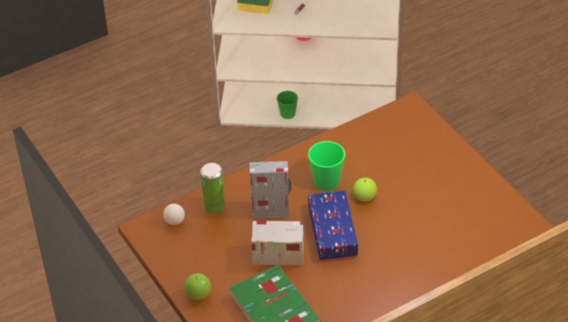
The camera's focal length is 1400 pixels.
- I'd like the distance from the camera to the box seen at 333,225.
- 3.39 m.
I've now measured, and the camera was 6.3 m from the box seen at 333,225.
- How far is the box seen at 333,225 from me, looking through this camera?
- 6.3 m.
